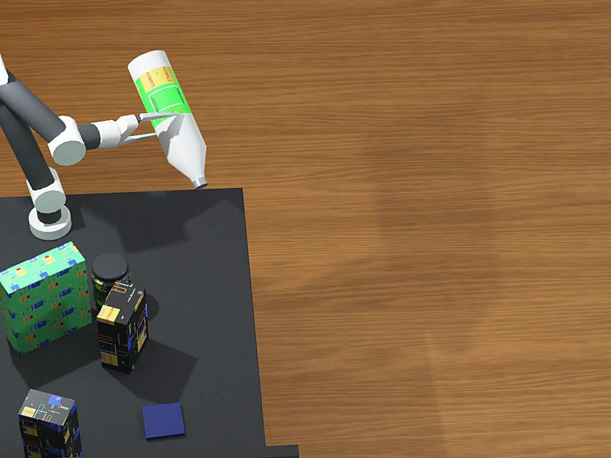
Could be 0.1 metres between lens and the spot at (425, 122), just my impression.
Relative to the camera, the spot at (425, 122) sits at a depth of 4.44 metres.
